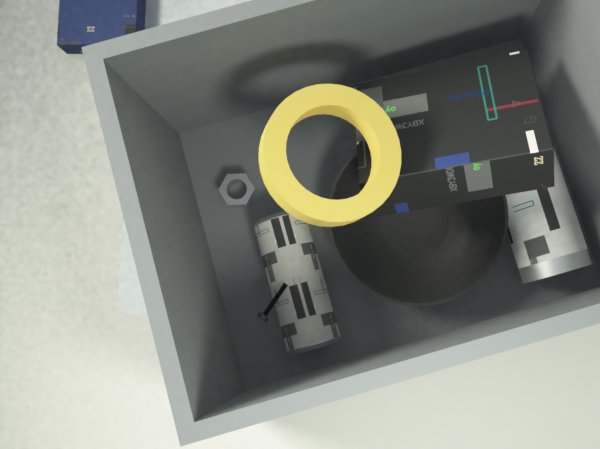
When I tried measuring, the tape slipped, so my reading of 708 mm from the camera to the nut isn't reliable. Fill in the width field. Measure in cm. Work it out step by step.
Distance from the camera ≈ 71.7 cm
Edges: (224, 199), (251, 182)
Span in pixels = √((251 - 224)² + (199 - 182)²) = 32 px
Focal length ≈ 710 px
Actual span = distance from the camera · span in pixels / focal length = 71.7 · 32 / 710 = 3.2 cm
